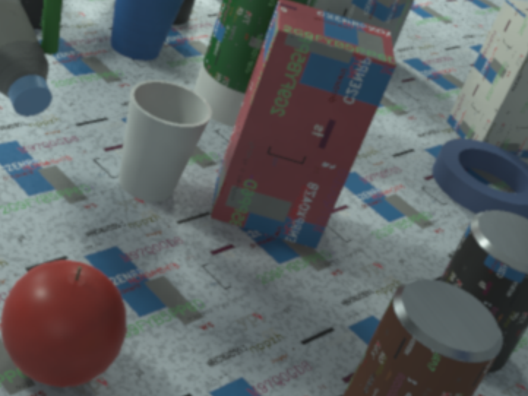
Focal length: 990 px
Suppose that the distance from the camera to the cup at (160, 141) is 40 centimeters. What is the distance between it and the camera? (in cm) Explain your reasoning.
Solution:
Depth ~ 40.0 cm (your figure)
So the depth is 40.0 cm.
